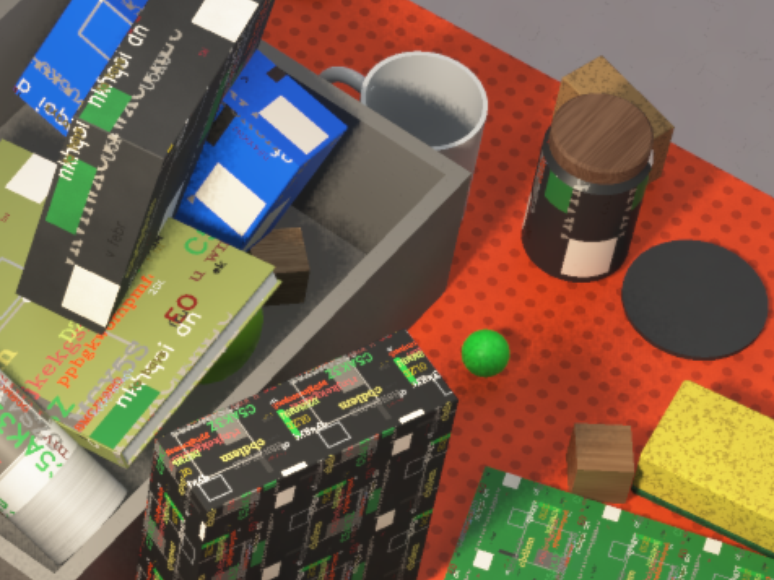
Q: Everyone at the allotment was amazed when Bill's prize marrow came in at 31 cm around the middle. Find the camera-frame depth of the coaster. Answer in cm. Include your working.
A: True span ≈ 8.9 cm
Edges: (630, 268), (760, 332)
Apparent span = √((760 − 630)² + (332 − 268)²) = 145 px
Focal length ≈ 4560 px
Distance from the camera = focal length × true span / apparent span = 4560 × 8.9 / 145 = 279.9 cm
